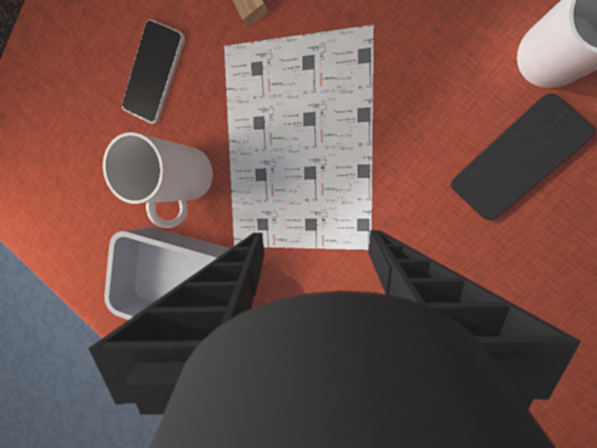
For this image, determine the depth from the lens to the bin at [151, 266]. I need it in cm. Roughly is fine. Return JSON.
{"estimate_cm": 48}
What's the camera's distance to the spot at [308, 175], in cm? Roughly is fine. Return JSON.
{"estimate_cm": 40}
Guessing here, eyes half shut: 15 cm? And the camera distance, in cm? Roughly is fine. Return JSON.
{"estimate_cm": 40}
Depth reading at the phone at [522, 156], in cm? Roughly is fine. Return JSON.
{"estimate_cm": 34}
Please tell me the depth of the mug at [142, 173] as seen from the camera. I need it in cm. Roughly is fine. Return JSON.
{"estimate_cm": 40}
